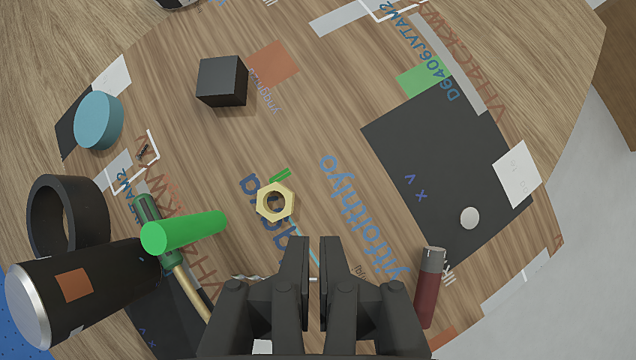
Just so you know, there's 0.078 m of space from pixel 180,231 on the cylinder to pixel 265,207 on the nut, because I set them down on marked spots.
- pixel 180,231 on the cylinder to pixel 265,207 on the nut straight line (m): 0.078
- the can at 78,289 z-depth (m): 0.122
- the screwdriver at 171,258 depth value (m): 0.209
